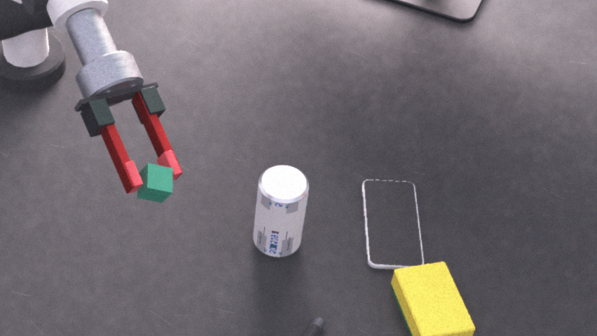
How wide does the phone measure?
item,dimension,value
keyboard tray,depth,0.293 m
0.075 m.
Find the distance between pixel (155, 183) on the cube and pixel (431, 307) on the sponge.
0.413 m.
